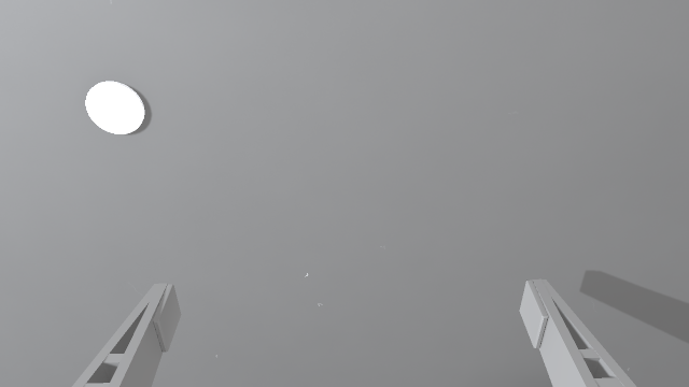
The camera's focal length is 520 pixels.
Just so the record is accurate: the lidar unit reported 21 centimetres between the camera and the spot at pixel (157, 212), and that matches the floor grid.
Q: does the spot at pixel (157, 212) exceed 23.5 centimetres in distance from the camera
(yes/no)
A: no
